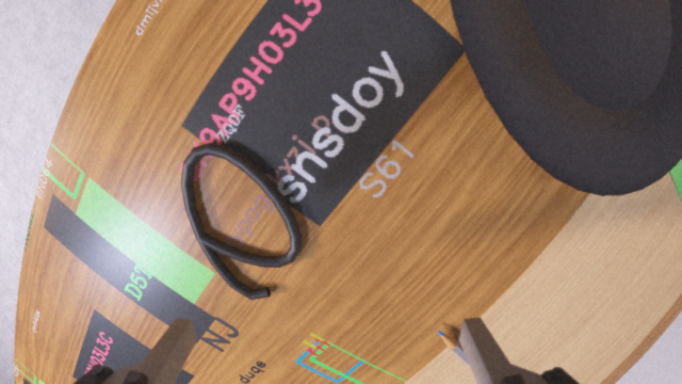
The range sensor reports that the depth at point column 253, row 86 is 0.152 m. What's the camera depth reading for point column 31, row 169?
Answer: That's 0.887 m.
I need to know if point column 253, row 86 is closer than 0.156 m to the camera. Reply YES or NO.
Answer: YES
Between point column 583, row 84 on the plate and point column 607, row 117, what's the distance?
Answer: 0.026 m
